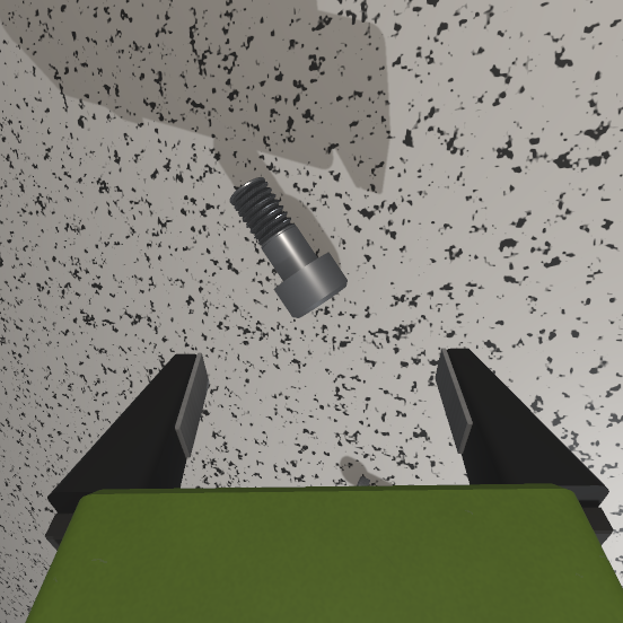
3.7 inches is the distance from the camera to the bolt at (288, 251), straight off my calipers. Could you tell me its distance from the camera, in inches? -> 3.7 inches
